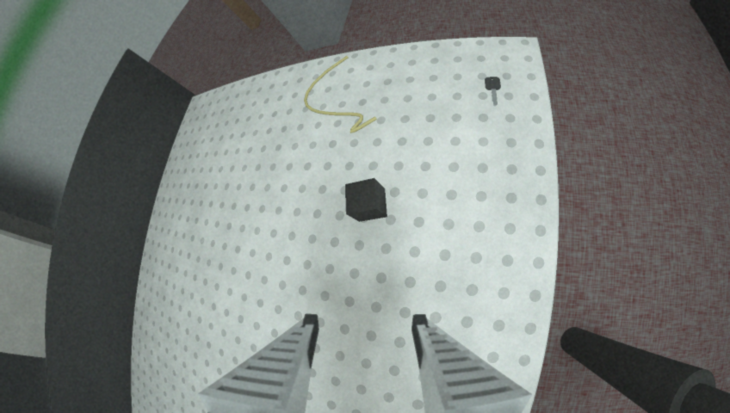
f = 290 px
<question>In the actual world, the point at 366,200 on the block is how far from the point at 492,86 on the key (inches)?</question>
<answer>I get 10 in.</answer>
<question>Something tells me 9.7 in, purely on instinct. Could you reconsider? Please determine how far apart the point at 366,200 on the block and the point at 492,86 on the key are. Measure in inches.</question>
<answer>Just about 10 in.</answer>
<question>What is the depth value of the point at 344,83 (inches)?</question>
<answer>Roughly 19.8 in.</answer>
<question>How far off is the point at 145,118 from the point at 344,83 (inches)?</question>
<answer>About 22.5 in, straight-line.</answer>
